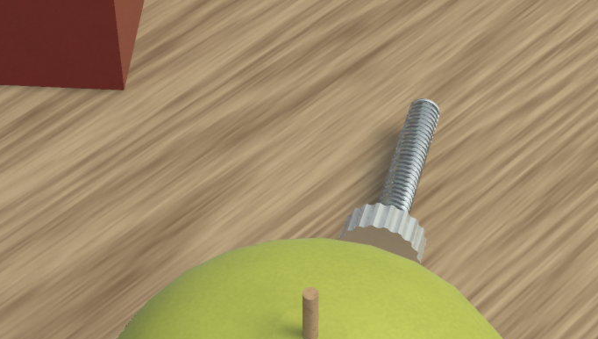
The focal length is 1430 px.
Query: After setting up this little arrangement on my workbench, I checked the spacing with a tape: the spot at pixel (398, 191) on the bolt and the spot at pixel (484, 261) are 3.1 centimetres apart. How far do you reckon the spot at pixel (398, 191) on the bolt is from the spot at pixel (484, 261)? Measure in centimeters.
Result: 3.1 centimeters
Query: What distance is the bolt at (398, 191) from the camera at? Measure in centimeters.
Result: 39.6 centimeters
